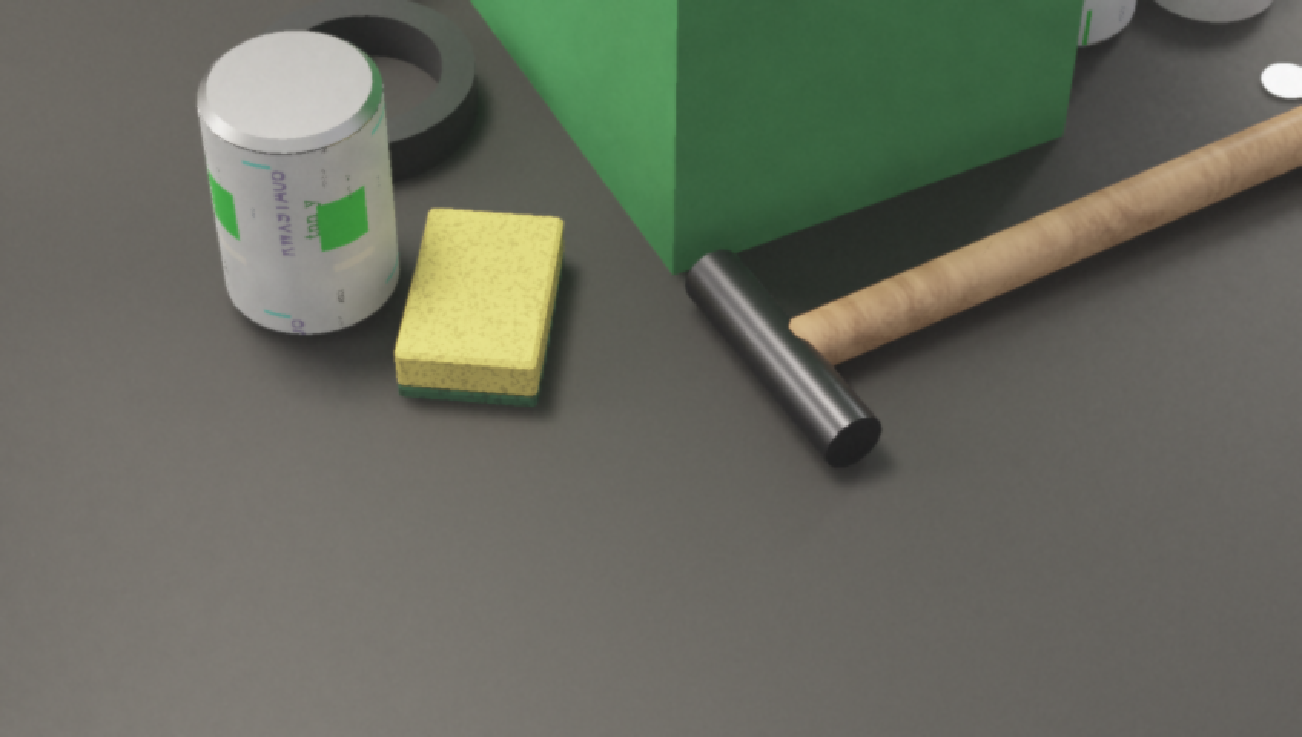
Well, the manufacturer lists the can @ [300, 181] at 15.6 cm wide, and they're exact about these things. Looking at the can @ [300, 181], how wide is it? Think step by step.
True span = 15.6 cm (given)
There's nothing to calculate: the width is 15.6 cm.
